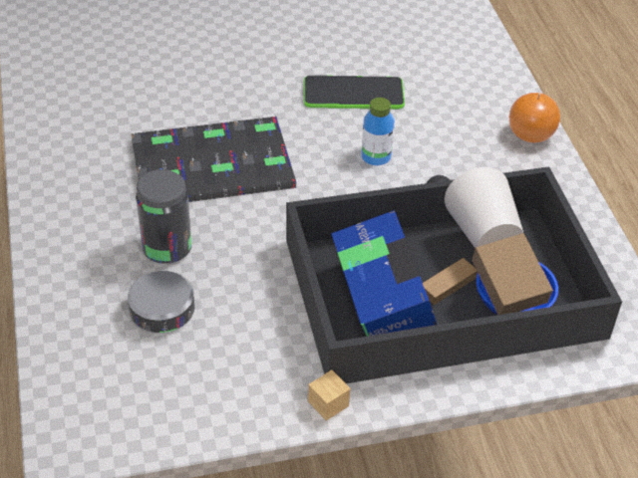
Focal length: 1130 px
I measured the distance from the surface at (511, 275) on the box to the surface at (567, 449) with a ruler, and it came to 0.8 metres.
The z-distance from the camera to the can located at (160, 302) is 1.5 metres.
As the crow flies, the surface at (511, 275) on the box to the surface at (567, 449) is 0.8 metres.
